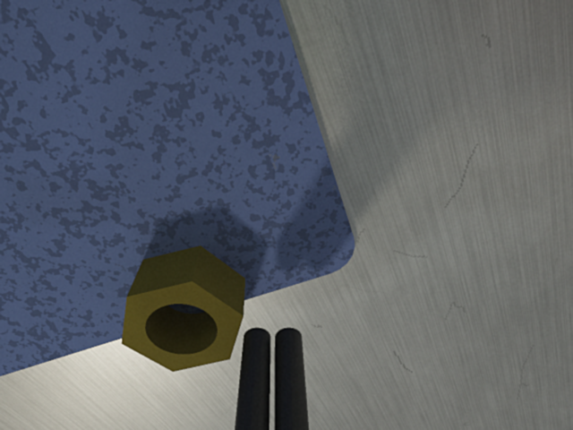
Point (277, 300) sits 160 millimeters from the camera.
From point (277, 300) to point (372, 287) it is 39 millimeters.
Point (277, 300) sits 160 millimeters from the camera.
